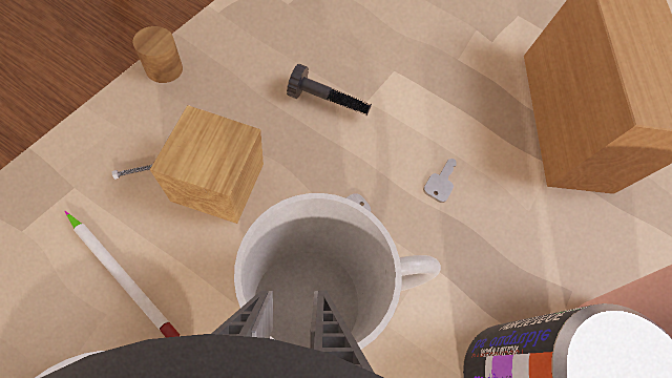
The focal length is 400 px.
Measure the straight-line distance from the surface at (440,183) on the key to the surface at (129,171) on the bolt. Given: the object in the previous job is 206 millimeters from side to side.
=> About 247 millimeters, straight-line.
